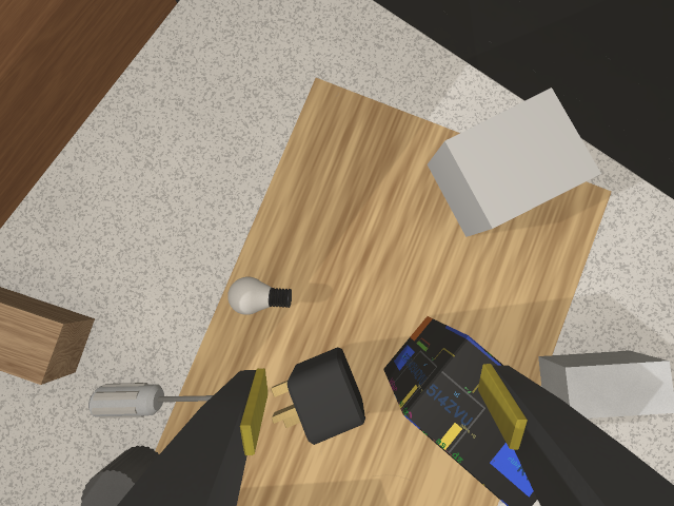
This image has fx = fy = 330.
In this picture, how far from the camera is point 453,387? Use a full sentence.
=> The camera sees point 453,387 at a depth of 15.8 cm.
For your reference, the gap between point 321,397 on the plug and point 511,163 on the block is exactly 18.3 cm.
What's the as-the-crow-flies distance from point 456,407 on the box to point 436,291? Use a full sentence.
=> The direct distance between point 456,407 on the box and point 436,291 works out to 9.7 cm.
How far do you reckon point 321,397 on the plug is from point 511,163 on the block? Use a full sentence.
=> The segment joining point 321,397 on the plug and point 511,163 on the block has a length of 18.3 cm.
